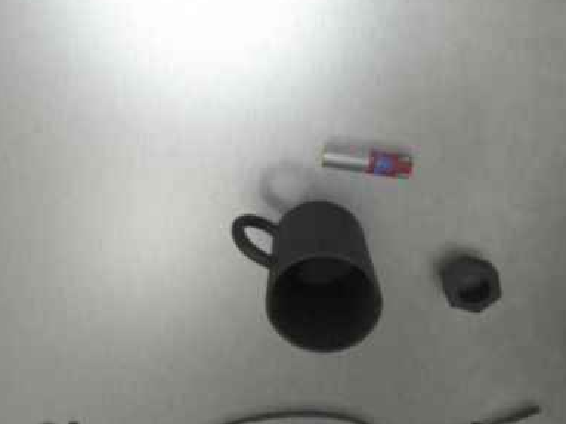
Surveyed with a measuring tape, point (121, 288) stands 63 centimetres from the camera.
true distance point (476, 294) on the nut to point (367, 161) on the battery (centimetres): 20
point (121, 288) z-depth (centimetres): 63
